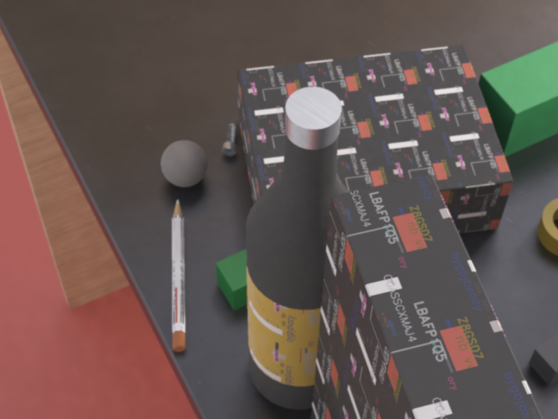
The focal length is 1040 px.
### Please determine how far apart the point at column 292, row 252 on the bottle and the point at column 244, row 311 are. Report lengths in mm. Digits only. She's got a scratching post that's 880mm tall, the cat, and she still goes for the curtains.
219

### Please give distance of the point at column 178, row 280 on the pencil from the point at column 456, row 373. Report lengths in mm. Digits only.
387

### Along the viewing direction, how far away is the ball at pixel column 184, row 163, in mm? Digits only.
869

